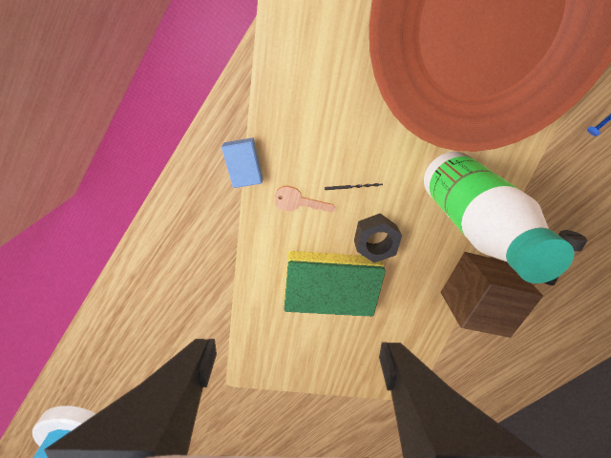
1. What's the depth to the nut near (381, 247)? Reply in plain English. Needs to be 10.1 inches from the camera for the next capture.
I'd estimate 13.1 inches.
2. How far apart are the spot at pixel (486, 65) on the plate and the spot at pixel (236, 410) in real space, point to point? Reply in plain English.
It's about 19.4 inches.
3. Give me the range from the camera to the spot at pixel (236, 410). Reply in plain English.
Approximately 18.5 inches.
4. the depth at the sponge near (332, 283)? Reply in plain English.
That's 13.2 inches.
